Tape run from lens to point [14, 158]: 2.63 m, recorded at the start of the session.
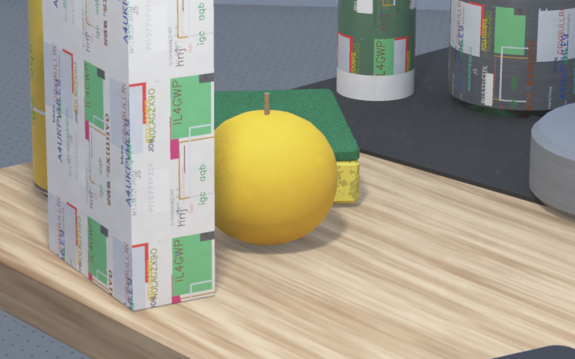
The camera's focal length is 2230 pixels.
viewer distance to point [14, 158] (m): 2.63
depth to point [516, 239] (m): 0.81
